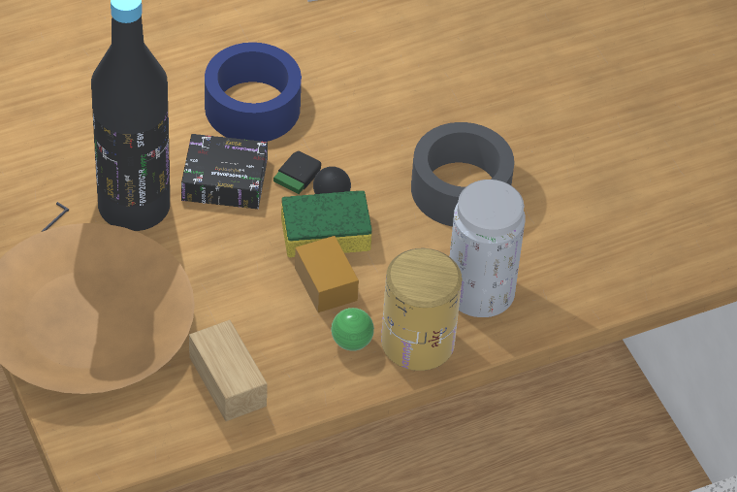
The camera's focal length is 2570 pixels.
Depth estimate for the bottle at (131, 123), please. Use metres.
2.54 meters.
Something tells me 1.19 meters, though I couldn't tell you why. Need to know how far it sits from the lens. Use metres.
2.54 meters.
